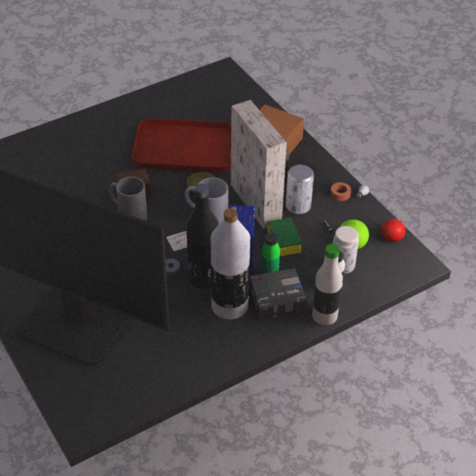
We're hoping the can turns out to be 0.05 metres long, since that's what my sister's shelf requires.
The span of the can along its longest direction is 0.13 metres.
